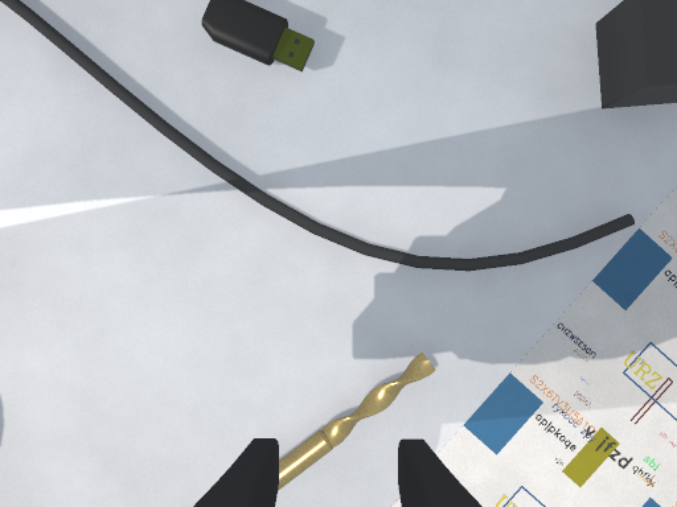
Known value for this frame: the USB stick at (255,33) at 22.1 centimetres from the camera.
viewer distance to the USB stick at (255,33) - 22.1 centimetres
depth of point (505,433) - 23.5 centimetres
